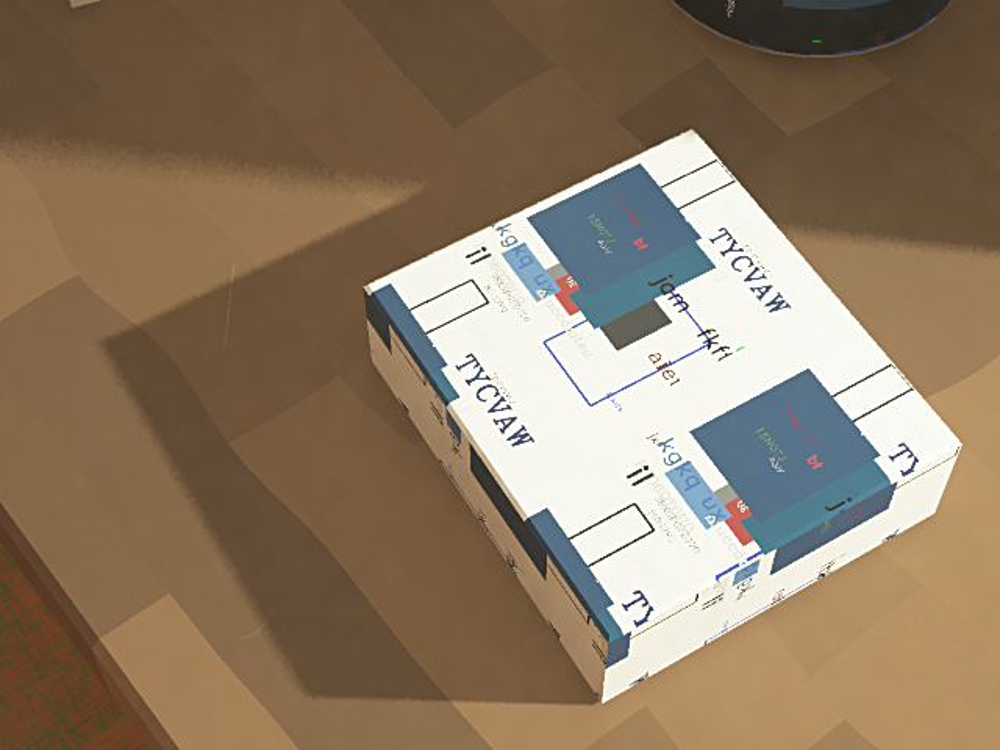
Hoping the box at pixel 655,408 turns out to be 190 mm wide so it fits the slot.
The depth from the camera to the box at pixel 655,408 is 326 mm.
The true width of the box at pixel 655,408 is 76 mm.
